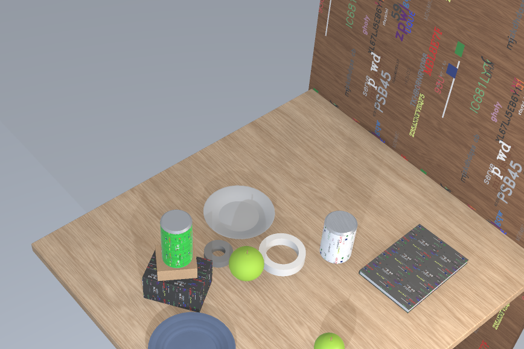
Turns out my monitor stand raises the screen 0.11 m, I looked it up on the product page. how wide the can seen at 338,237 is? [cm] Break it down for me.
Depth ≈ 188.8 cm
Opposite edges: (322, 234), (354, 240)
Apparent span = √((354 − 322)² + (240 − 234)²) = 33 px
Focal length ≈ 840 px
Real span = depth × apparent span ÷ focal length = 188.8 × 33 ÷ 840 = 7.4 cm
